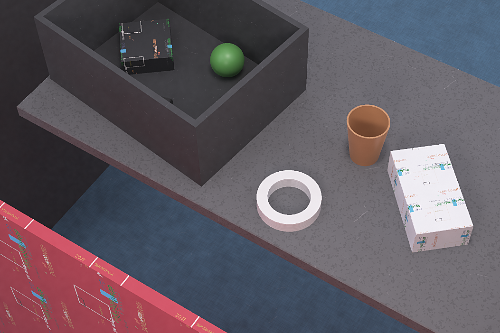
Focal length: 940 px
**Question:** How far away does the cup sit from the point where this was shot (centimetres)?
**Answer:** 172 cm

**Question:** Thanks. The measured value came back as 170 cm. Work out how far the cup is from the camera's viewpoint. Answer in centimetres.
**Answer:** 170 cm

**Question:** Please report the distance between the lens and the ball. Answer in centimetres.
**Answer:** 178 cm

